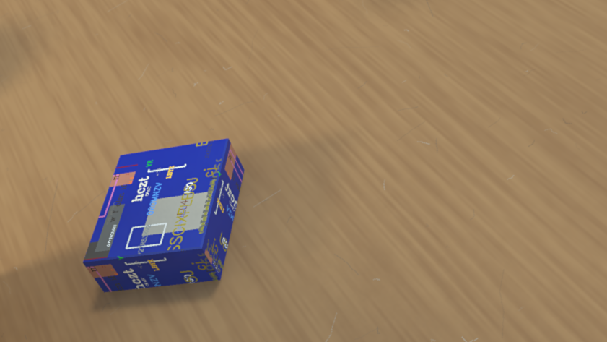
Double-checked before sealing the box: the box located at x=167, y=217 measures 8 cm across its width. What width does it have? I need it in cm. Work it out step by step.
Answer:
Real size = 8.0 cm (given)
Answer: 8.0 cm
